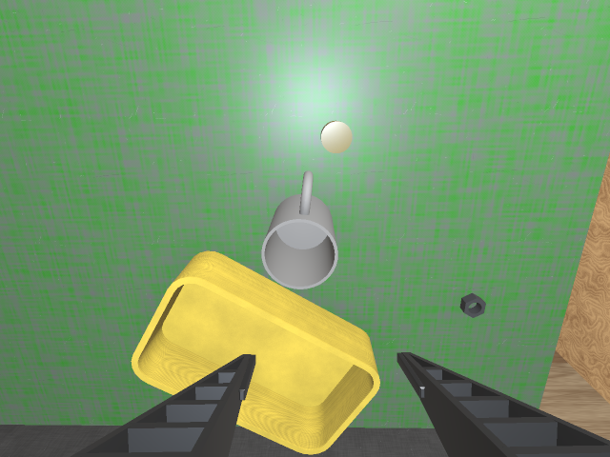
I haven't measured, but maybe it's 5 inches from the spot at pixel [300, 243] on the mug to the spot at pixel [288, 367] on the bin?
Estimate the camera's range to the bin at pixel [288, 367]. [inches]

19.2

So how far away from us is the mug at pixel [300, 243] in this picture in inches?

16.6

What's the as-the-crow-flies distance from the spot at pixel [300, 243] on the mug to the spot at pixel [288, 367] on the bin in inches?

7.7

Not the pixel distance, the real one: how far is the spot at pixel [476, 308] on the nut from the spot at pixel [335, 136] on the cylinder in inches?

11.5

